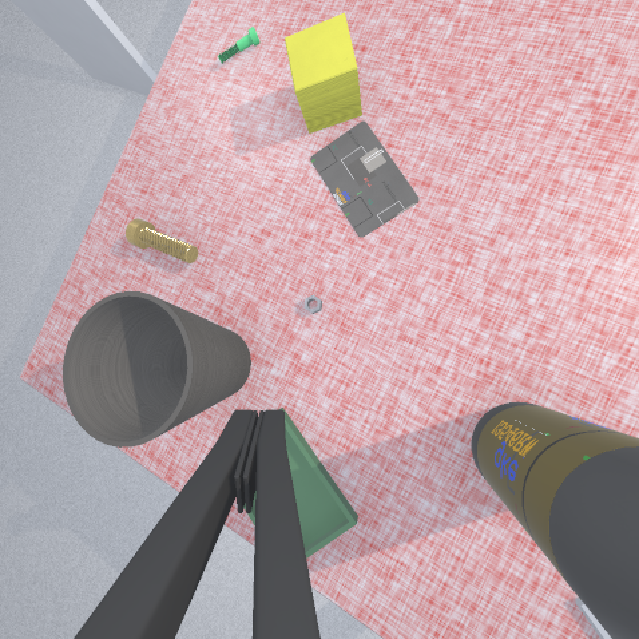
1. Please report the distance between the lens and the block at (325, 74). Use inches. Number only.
8.9
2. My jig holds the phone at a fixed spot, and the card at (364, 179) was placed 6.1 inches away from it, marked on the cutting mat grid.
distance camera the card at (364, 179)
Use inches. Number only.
6.1
